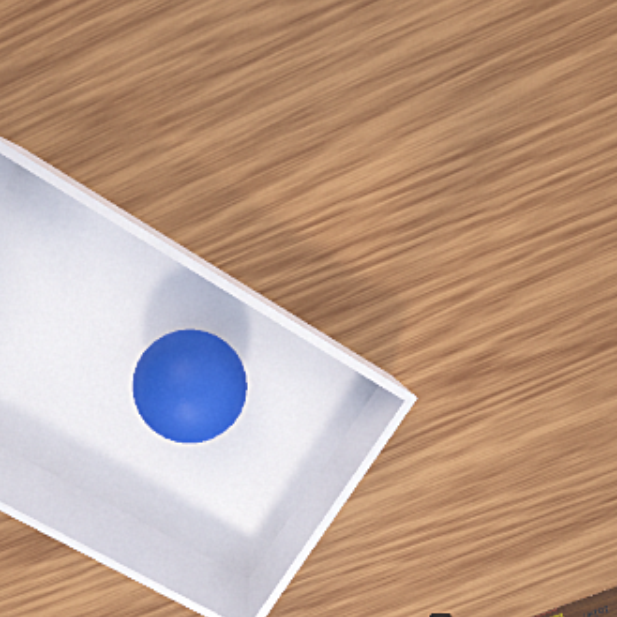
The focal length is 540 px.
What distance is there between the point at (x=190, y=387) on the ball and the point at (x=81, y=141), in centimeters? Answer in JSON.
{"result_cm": 10.6}
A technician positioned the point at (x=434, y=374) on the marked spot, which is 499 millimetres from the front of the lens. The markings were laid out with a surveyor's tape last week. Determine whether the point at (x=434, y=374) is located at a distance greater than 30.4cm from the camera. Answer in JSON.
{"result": true}
